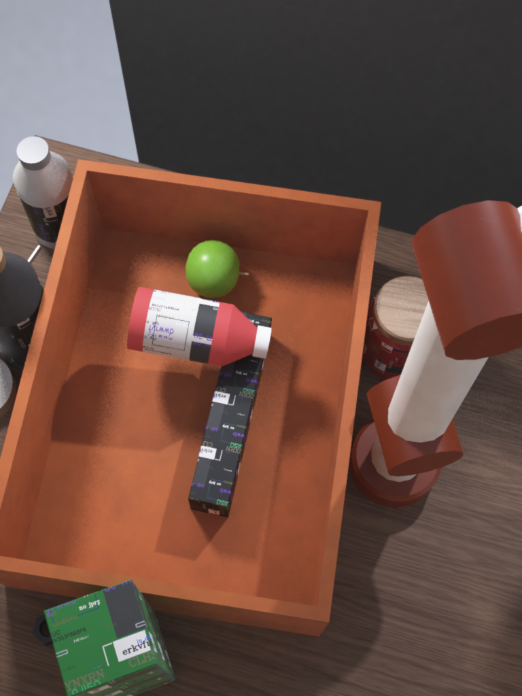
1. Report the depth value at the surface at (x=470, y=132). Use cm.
130.4
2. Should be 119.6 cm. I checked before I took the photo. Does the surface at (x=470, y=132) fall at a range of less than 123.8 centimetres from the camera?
Yes
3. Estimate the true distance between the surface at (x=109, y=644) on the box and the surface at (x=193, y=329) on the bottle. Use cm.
28.3
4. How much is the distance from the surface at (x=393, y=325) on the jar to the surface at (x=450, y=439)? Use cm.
12.9
